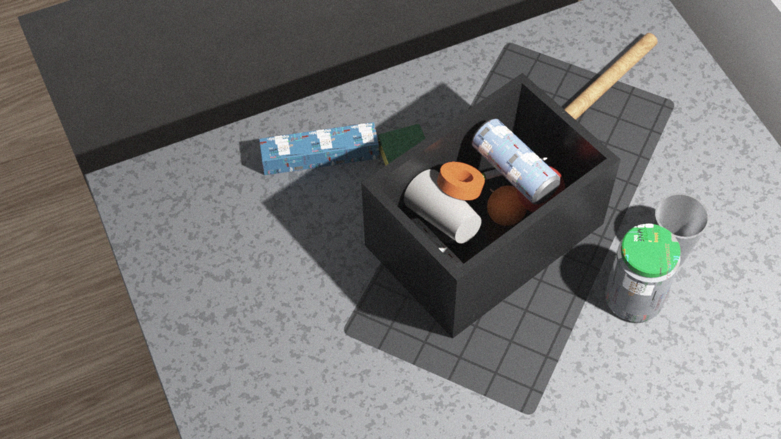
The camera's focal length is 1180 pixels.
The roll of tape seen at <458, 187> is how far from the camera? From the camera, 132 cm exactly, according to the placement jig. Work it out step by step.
Distance ≈ 132.0 cm (from the question)
Answer: 132.0 cm
